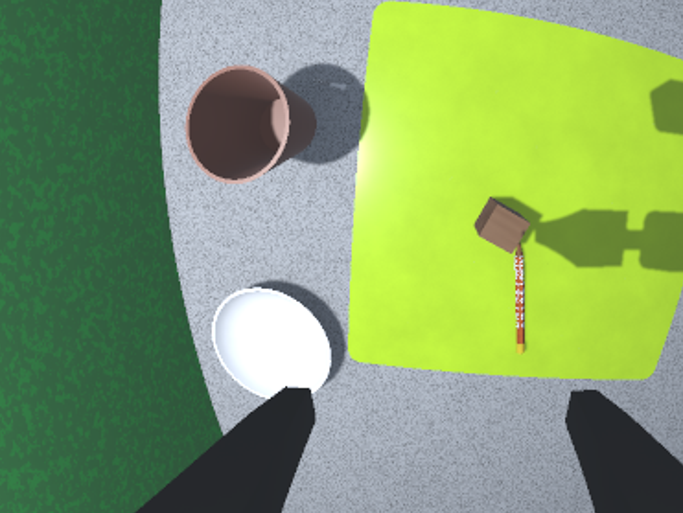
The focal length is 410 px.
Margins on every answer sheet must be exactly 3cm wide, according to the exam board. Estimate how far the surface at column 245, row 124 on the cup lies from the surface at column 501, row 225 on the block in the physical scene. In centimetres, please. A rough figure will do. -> 24cm
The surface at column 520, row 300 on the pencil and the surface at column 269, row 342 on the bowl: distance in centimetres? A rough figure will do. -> 27cm
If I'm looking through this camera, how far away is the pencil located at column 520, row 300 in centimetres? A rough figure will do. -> 36cm
